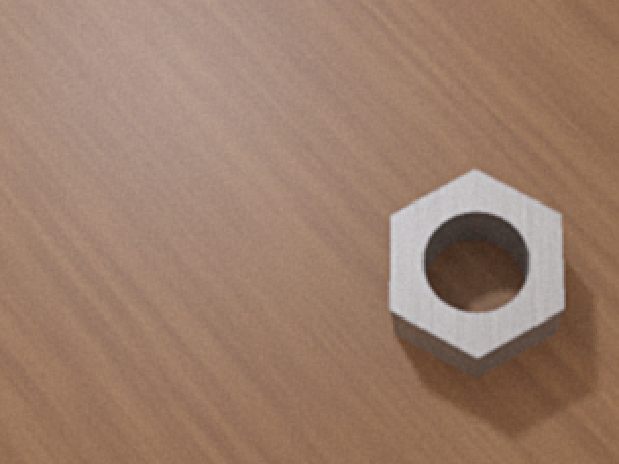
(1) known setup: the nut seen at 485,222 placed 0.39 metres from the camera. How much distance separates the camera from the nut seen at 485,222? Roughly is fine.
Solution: 0.39 metres
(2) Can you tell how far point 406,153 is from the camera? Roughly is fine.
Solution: 0.42 metres
